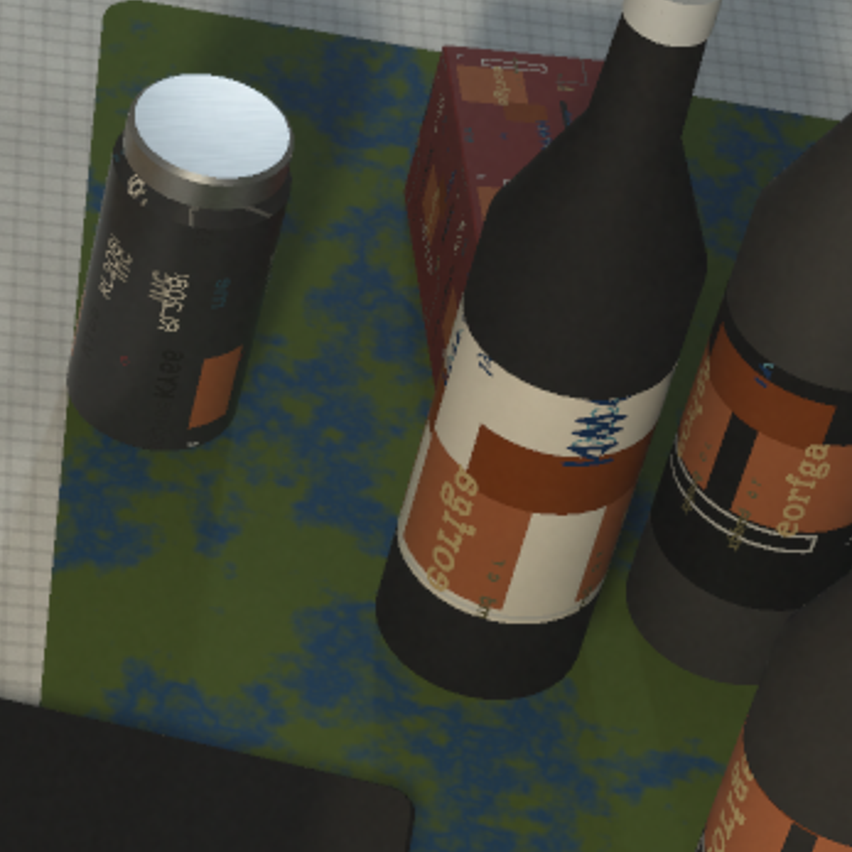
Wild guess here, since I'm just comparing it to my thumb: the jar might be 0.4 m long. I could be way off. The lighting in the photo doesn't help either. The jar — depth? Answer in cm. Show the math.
True size ≈ 14.0 cm
Opposite edges: (137, 444), (223, 78)
Size in pixels = √((223 − 137)² + (444 − 78)²) = 376 px
Focal length ≈ 4400 px
Distance = focal length × true size ÷ size in pixels = 4400 × 14.0 ÷ 376 = 163.8 cm
